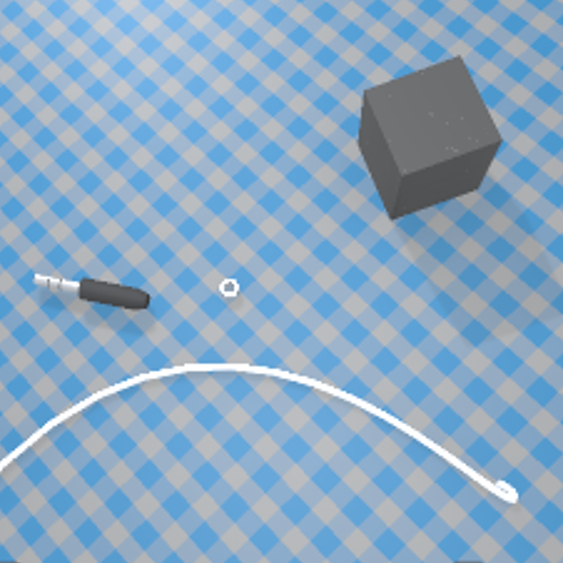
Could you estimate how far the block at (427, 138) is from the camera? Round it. 14 inches
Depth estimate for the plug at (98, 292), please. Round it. 15 inches
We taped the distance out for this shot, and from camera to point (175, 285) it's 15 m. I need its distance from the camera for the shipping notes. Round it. It looks closer to 15 inches, so I'd double-check that 15 m.
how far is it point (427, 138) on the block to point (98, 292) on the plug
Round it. 8 inches
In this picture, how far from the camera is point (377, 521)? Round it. 13 inches
